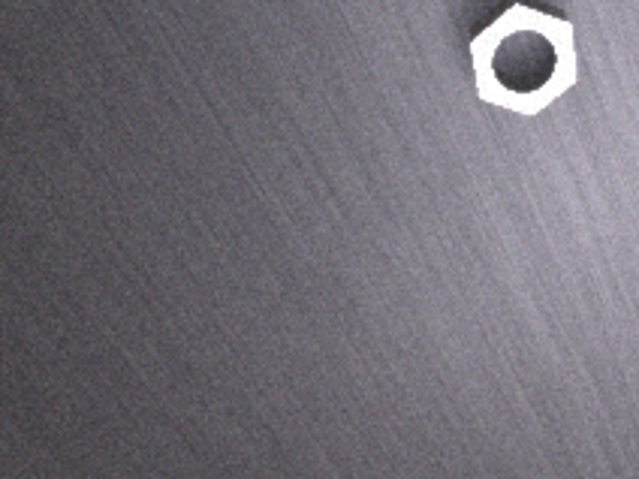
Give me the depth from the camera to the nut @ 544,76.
Approx. 7.3 in.

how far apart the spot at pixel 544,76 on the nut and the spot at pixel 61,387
Approx. 5.6 in.

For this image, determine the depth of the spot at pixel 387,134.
Approx. 8 in.

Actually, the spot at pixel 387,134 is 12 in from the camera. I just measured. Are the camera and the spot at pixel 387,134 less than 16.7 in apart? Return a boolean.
True

